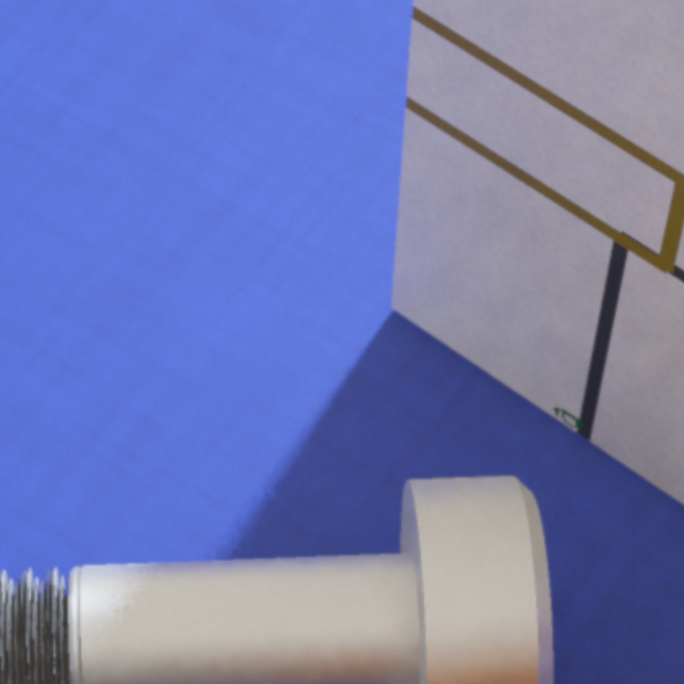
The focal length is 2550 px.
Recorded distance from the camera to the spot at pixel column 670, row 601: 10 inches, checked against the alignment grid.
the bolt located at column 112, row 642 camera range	9 inches
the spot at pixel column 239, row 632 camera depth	9 inches
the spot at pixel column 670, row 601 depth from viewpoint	10 inches
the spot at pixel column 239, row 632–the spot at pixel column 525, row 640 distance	1 inch
